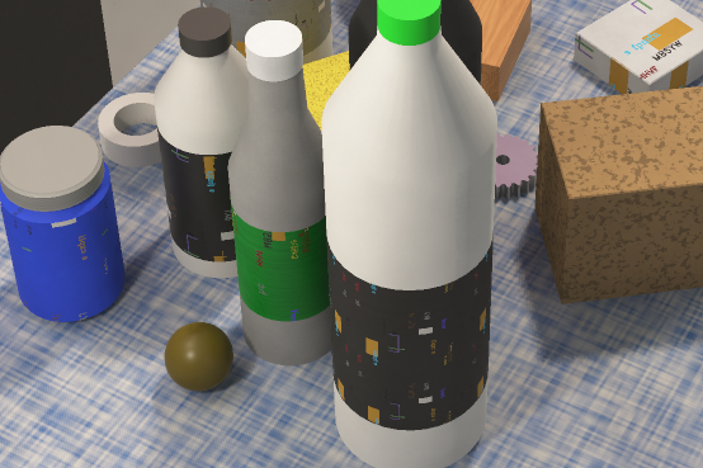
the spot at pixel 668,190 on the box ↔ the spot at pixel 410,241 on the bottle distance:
225 millimeters
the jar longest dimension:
121 millimeters
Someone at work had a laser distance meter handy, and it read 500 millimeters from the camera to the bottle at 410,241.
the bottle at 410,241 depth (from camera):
500 millimeters
